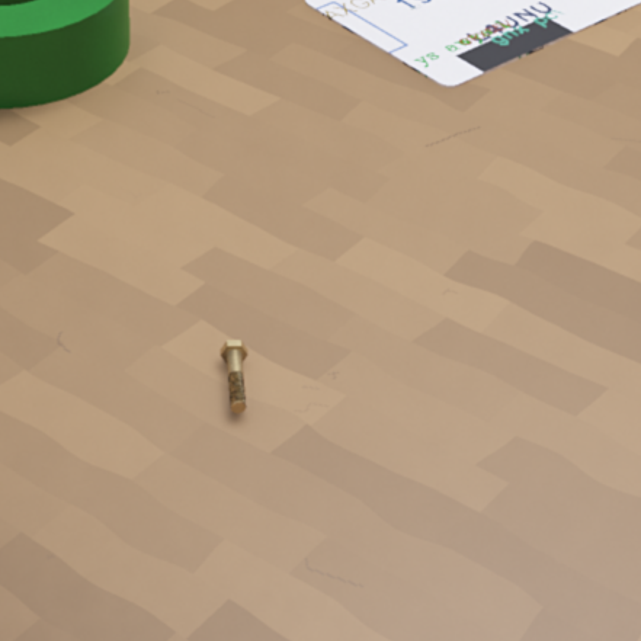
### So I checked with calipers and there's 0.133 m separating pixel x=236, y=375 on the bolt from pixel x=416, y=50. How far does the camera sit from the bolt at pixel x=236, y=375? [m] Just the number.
0.347

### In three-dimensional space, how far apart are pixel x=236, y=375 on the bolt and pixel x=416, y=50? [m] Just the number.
0.133

